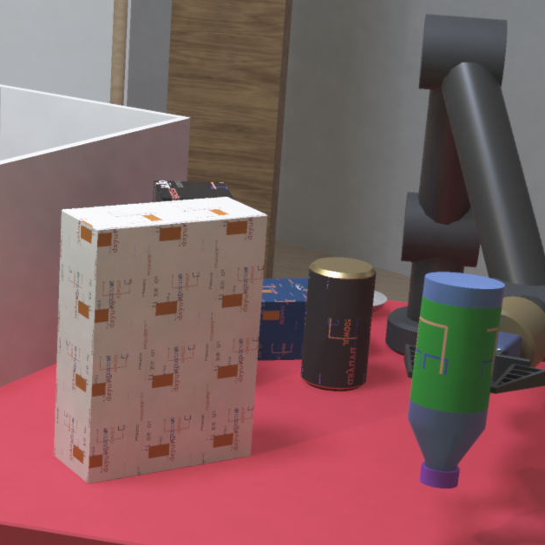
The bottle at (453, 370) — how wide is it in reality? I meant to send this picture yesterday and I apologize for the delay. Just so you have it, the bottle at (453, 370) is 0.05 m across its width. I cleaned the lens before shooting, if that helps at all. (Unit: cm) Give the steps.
Physical size ≈ 5.0 cm (as stated)
Answer: 5.0 cm
